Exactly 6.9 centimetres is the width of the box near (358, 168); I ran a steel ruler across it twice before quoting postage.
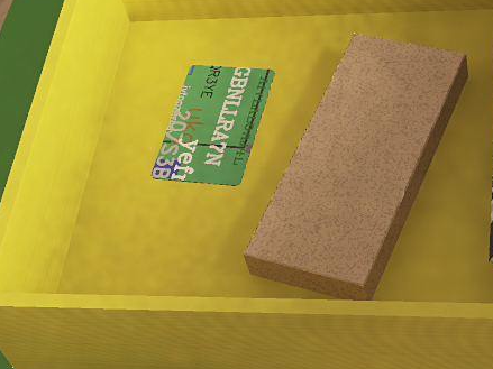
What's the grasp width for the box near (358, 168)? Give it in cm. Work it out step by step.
True span = 6.9 cm (from the question)
So the width is 6.9 cm.
